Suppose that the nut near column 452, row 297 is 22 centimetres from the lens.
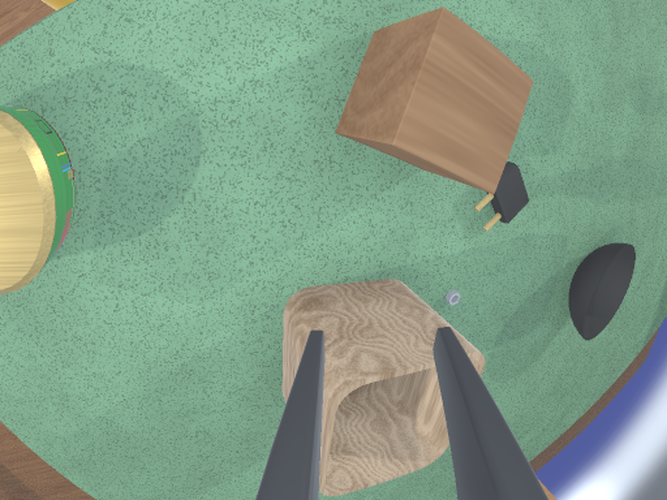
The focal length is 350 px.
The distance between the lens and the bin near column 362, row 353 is 13.3 centimetres.
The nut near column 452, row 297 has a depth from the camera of 22 centimetres.
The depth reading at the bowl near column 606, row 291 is 29.9 centimetres.
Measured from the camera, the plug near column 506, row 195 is 19.3 centimetres away.
